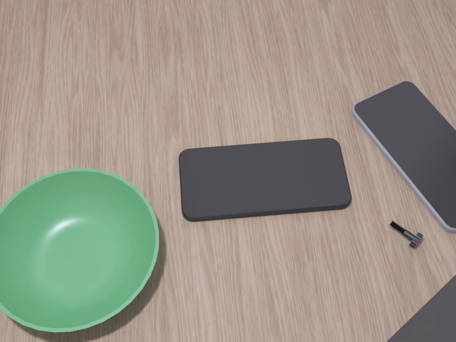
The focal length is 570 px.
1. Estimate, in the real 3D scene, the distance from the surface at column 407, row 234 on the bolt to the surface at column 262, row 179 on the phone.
roughly 138 millimeters
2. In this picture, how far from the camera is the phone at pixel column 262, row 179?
roughly 531 millimeters
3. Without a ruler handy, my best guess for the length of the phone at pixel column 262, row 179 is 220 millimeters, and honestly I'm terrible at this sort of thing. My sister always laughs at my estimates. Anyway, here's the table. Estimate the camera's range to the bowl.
roughly 500 millimeters
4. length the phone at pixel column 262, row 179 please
roughly 156 millimeters
